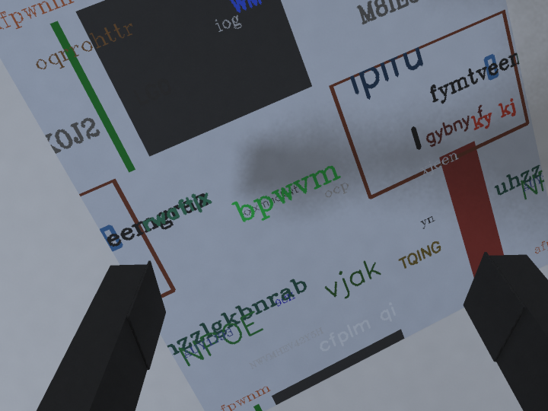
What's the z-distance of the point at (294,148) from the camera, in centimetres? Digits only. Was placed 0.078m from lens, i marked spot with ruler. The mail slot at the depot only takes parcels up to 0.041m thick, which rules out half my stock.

7.8

